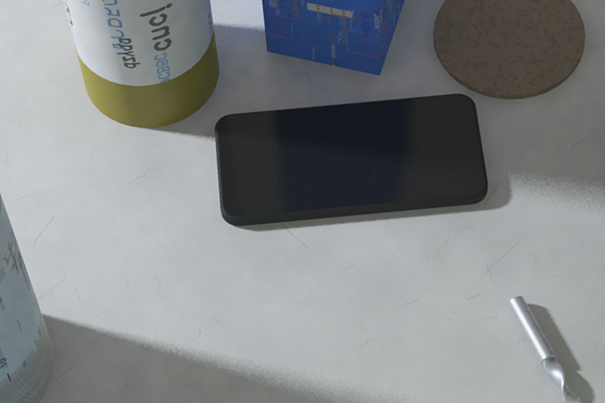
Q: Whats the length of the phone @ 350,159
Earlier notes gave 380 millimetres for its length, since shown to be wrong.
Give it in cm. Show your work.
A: Depth ≈ 101.1 cm
Endpoints: (217, 171), (482, 147)
Size in the image = √((482 − 217)² + (171 − 147)²) = 266 px
Focal length ≈ 1870 px
Physical size = depth × size in the image ÷ focal length = 101.1 × 266 ÷ 1870 = 14.4 cm
